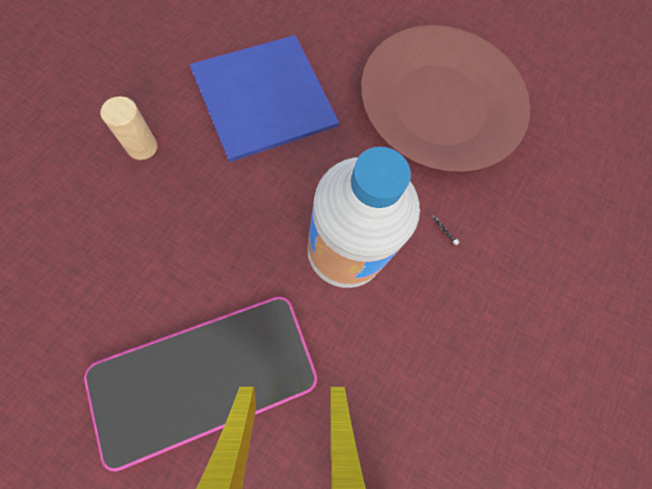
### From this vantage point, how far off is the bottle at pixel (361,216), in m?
The distance between the lens and the bottle at pixel (361,216) is 0.226 meters.

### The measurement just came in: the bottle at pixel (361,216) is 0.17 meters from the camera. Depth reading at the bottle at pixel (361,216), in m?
The bottle at pixel (361,216) has a depth from the camera of 0.17 meters.

